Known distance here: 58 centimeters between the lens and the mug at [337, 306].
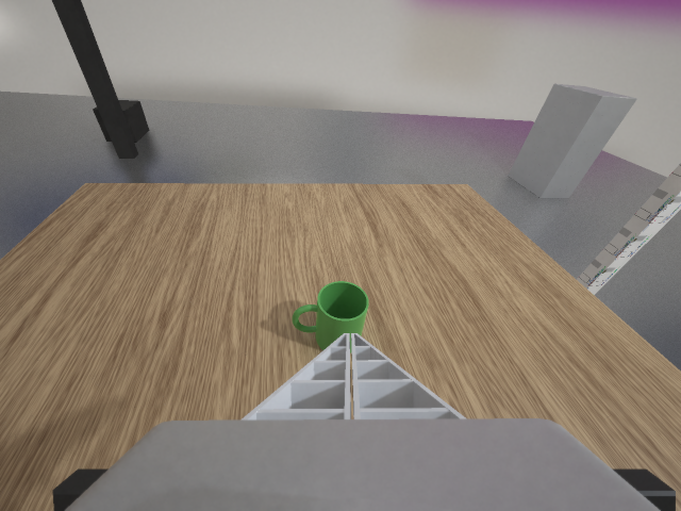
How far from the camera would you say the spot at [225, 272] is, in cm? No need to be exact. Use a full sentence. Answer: Seen from the camera, the spot at [225, 272] lies at a depth of 68 centimeters.
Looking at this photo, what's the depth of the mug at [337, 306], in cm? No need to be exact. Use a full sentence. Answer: The mug at [337, 306] sits 58 centimeters from the camera.
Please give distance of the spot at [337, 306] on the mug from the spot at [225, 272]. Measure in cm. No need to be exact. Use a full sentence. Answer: Taking depth into account, the spot at [337, 306] on the mug and the spot at [225, 272] are 30 centimeters apart.
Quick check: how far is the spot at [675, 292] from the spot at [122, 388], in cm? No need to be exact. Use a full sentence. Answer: From the spot at [675, 292] to the spot at [122, 388] it is 335 centimeters.
